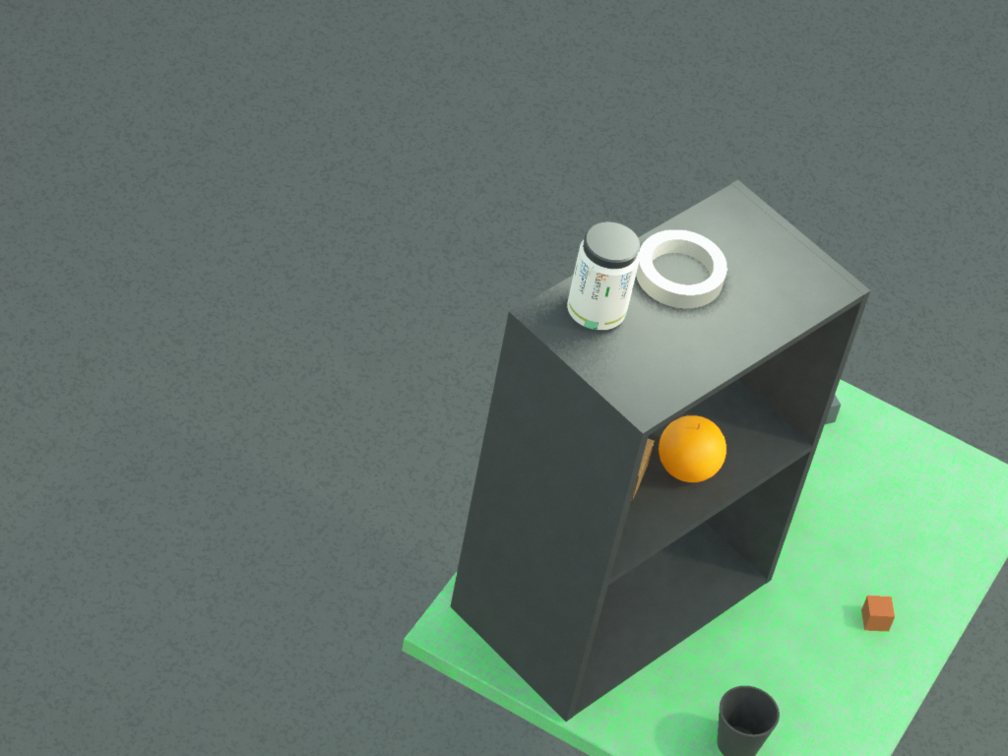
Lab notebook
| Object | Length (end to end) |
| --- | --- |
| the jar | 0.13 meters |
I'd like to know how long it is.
0.13 meters
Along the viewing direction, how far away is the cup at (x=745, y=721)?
around 3.54 meters
